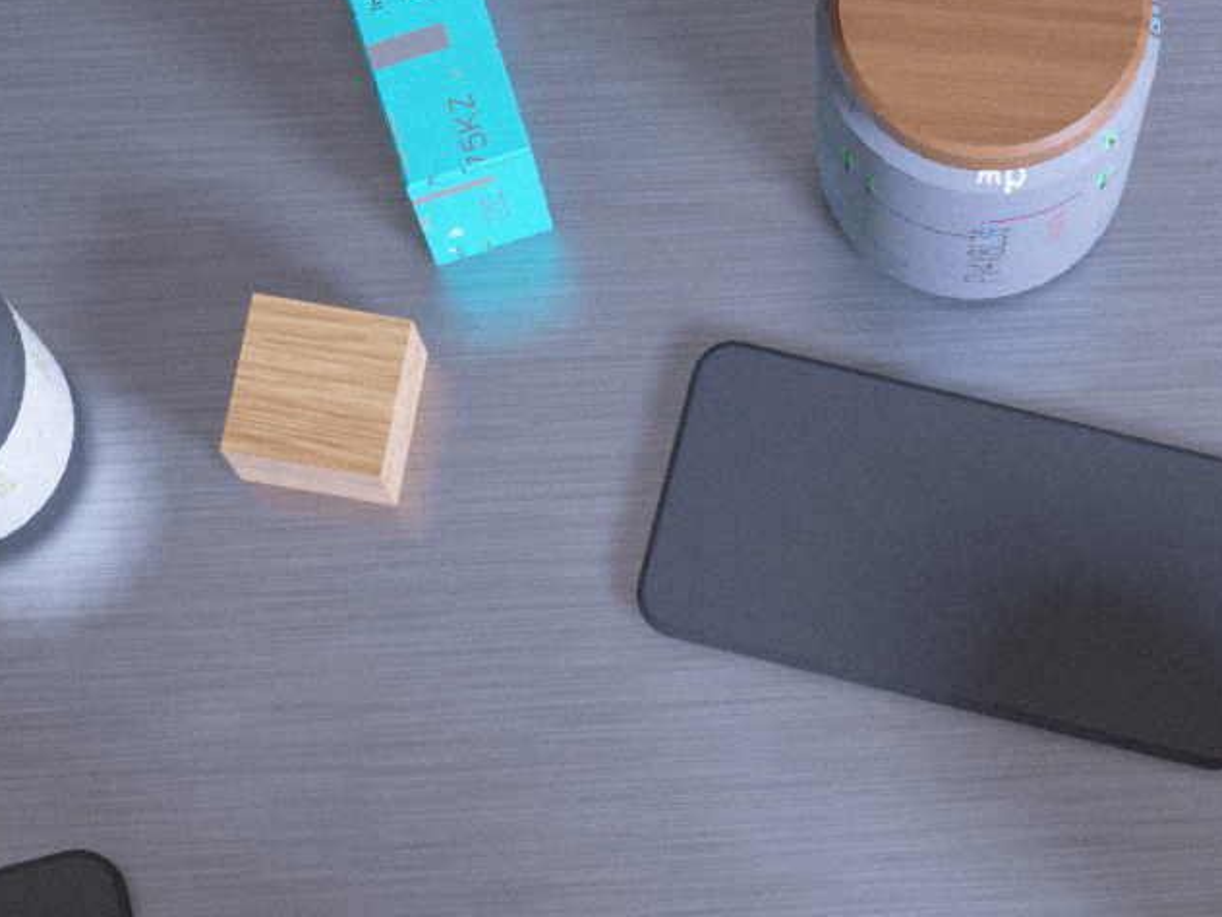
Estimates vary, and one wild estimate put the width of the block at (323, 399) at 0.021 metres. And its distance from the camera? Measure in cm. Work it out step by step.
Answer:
Physical span ≈ 4.3 cm
Edges: (234, 383), (414, 415)
Span in pixels = √((414 − 234)² + (415 − 383)²) = 183 px
Focal length ≈ 4220 px
Depth = focal length × physical span / span in pixels = 4220 × 4.3 / 183 = 99.2 cm
